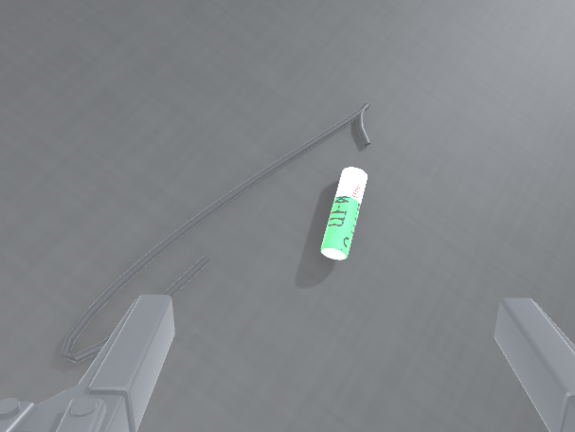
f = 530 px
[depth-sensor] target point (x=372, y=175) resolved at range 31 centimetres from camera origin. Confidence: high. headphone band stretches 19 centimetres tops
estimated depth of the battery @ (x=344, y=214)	28 centimetres
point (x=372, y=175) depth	31 centimetres
